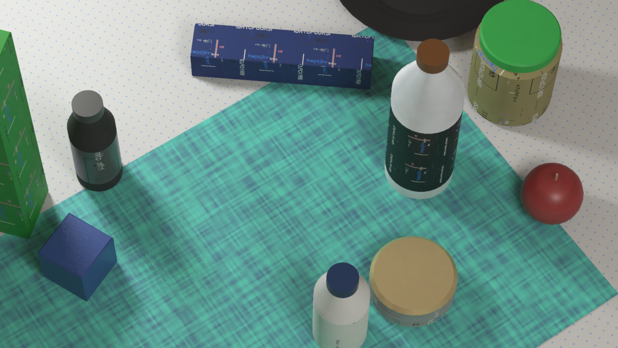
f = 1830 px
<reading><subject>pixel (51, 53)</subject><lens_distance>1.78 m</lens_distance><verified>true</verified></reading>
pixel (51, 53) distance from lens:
1.78 m
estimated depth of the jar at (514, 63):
1.65 m
